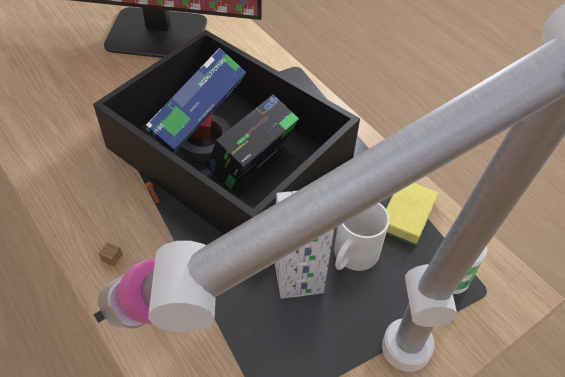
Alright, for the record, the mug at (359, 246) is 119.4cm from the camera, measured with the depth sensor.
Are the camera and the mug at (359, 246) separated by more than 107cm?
yes
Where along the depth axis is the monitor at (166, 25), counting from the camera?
approx. 172cm
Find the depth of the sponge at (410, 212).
approx. 131.8cm
